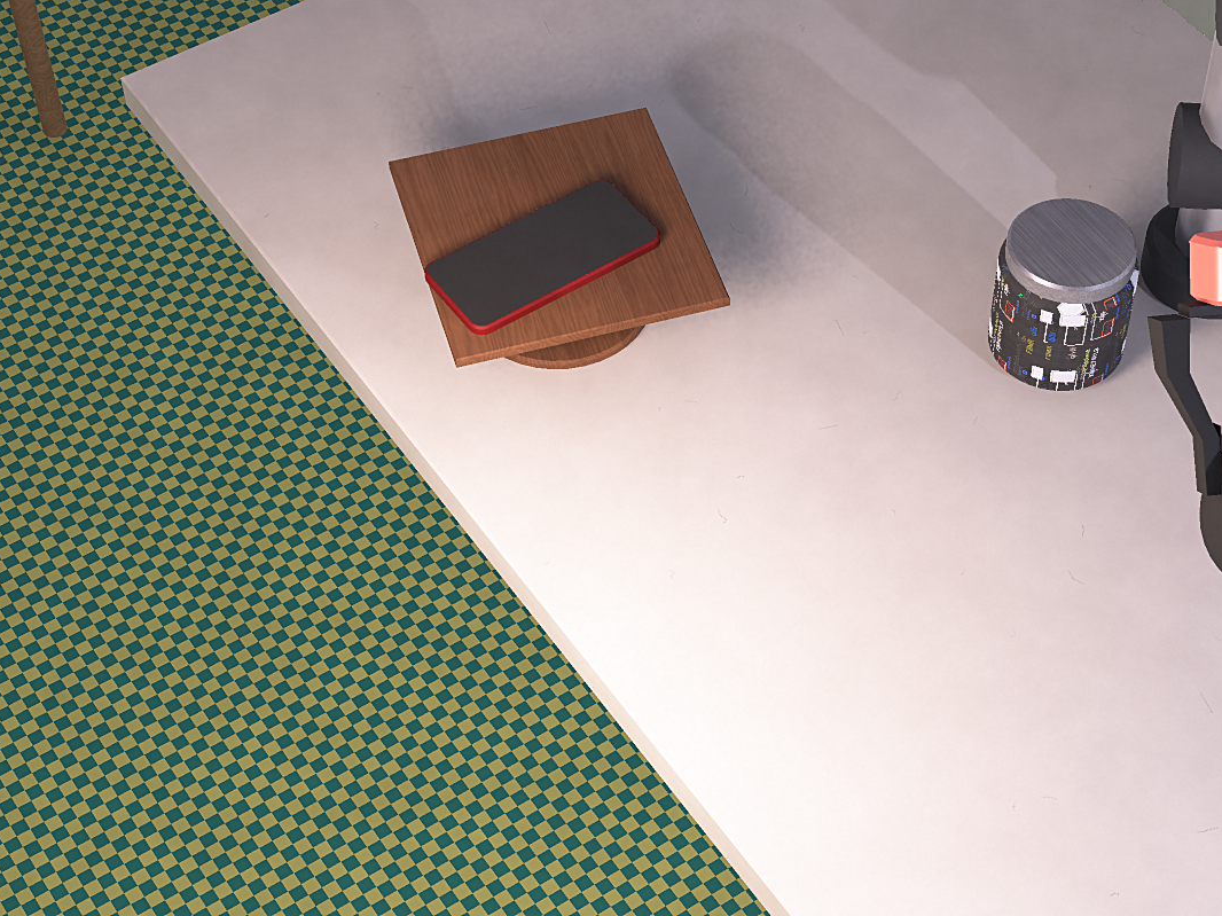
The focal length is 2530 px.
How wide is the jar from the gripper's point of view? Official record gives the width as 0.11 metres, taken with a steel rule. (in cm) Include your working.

Real size ≈ 11.0 cm (your figure)
There's nothing to calculate: the width is 11.0 cm.
